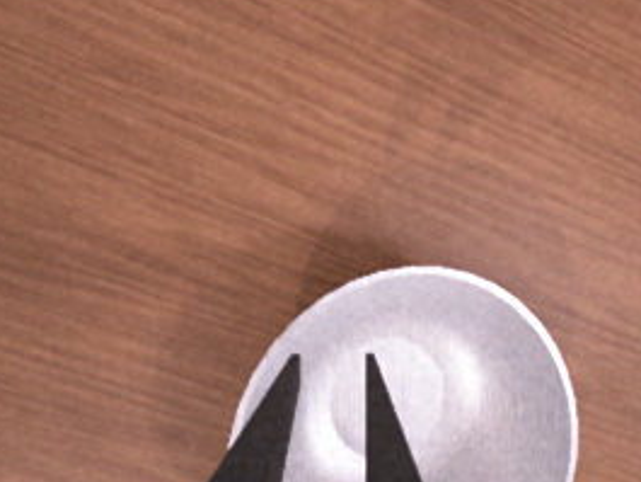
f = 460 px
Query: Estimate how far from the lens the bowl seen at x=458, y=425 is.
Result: about 0.28 meters
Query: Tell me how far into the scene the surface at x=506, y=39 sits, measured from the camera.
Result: about 0.26 meters
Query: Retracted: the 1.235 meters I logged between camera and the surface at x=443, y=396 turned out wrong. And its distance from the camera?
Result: about 0.279 meters
